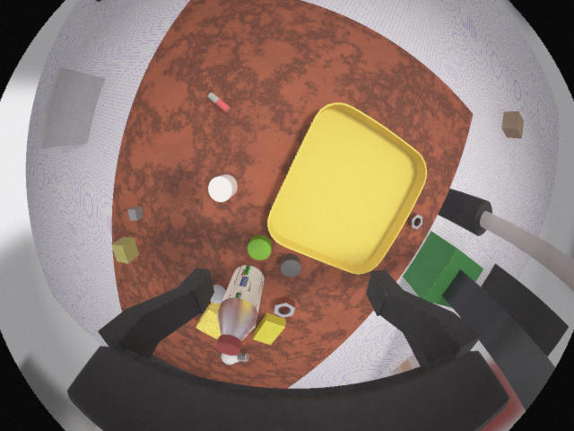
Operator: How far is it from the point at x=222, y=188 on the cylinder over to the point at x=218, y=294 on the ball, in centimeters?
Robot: They're about 19.8 centimetres apart.
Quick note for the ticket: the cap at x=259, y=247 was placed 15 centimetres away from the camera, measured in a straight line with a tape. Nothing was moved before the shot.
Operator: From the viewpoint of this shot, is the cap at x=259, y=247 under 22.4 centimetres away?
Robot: Yes.
